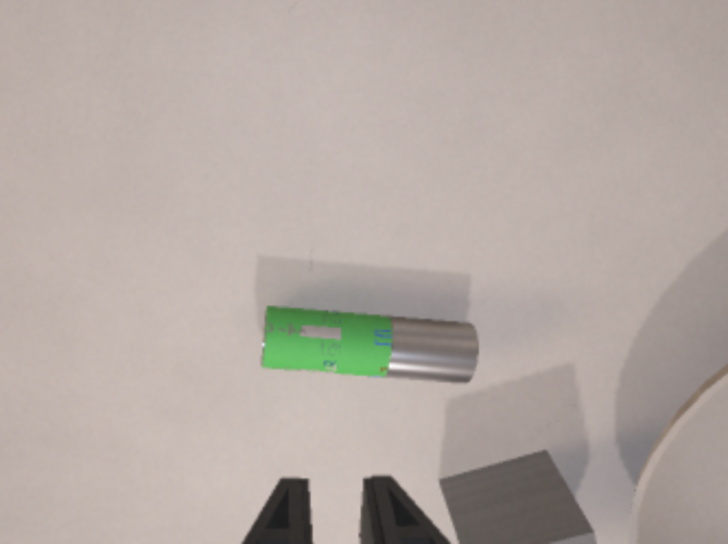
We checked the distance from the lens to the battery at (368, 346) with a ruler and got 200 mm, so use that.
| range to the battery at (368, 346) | 200 mm. |
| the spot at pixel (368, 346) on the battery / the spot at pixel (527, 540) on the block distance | 84 mm. |
